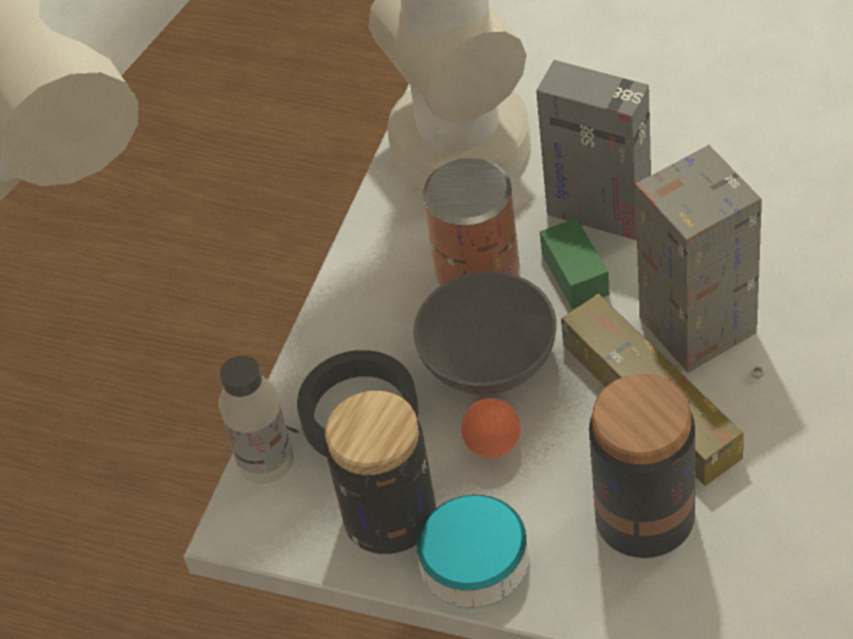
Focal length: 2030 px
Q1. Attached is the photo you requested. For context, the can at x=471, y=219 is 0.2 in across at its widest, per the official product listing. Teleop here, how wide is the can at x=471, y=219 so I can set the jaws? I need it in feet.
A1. That 0.2 in doesn't fit this picture. I'd estimate 0.2 ft.

